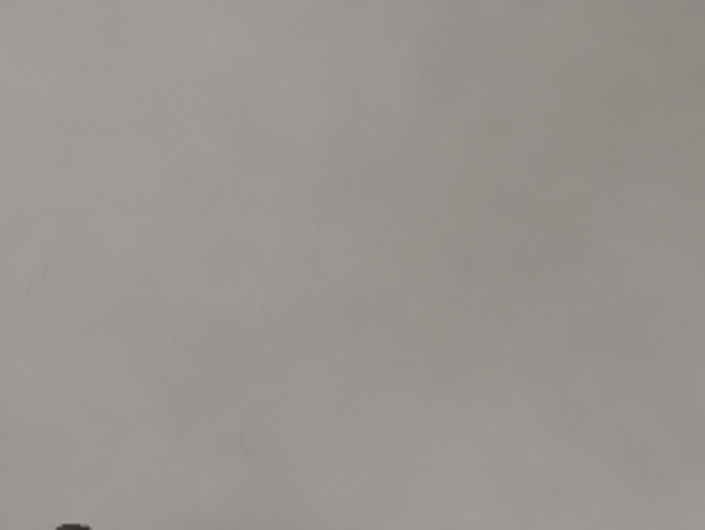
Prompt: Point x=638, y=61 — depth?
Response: 0.148 m

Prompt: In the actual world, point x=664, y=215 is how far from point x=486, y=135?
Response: 0.038 m

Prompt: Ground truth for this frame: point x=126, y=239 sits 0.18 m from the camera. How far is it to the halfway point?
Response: 0.09 m

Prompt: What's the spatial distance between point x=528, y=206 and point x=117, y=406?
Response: 0.102 m

